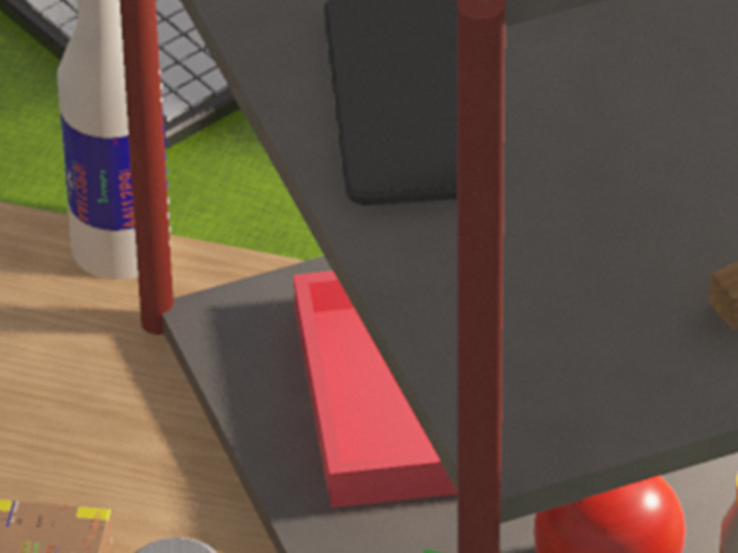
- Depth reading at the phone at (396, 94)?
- ~2.4 m.
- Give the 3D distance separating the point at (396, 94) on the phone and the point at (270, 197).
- ~0.45 m.
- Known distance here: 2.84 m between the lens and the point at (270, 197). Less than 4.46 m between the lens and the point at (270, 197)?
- Yep.
